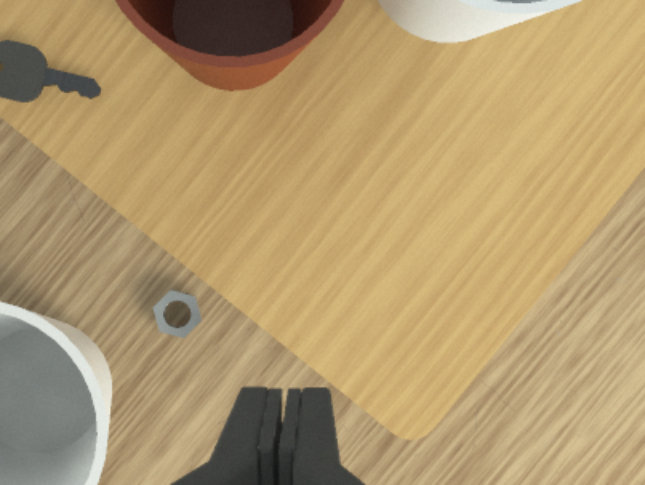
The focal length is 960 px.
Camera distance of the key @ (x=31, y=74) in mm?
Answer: 354
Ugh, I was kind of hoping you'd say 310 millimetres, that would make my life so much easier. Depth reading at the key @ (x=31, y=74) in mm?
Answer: 354
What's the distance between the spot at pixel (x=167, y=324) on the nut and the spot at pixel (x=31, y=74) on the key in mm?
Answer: 104
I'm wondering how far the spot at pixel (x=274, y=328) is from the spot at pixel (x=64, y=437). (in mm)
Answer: 88
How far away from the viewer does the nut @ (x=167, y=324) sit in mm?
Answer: 354
